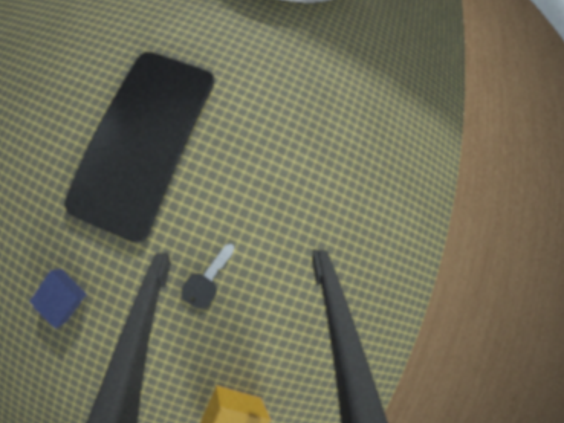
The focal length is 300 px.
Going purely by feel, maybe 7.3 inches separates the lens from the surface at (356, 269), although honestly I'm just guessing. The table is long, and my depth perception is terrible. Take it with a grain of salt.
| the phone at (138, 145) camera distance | 7.9 inches |
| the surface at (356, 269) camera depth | 9.6 inches |
